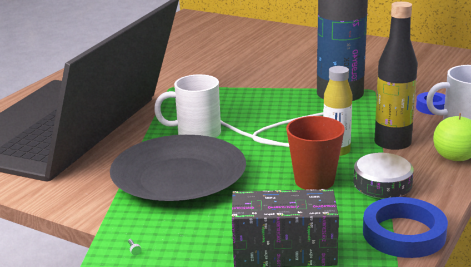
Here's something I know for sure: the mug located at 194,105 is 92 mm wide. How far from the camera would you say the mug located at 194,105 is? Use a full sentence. Seen from the camera, the mug located at 194,105 lies at a depth of 1052 mm.
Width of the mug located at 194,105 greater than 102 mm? no
